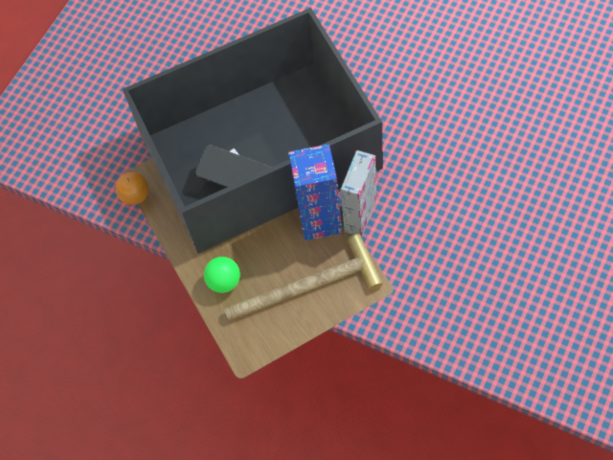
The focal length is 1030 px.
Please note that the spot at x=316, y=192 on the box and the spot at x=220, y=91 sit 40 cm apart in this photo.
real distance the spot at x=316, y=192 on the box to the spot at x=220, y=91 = 40 cm
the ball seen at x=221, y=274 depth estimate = 190 cm
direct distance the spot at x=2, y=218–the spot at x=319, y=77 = 125 cm
